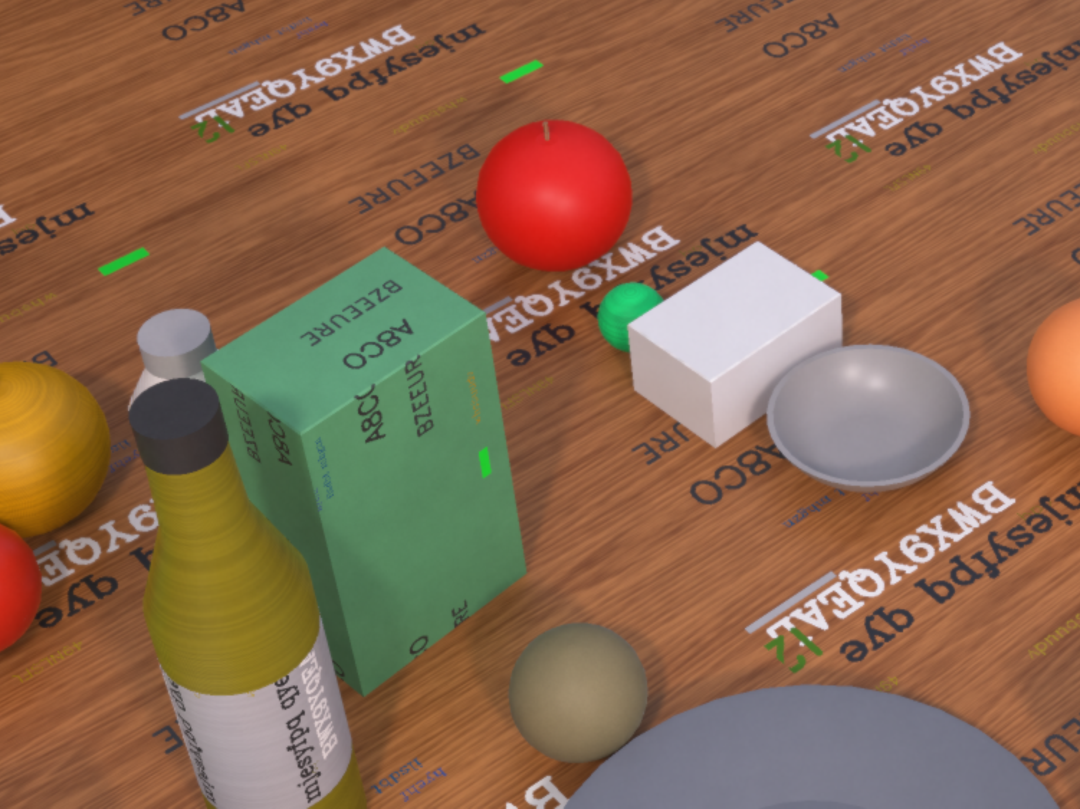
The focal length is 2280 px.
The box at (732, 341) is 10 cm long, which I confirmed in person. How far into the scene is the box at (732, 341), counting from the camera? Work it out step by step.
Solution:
Physical size ≈ 10.0 cm (from the question)
Endpoints: (650, 401), (820, 282)
Apparent size = √((820 − 650)² + (401 − 282)²) = 208 px
Distance from the camera = focal length × physical size ÷ apparent size = 2280 × 10.0 ÷ 208 = 109.6 cm
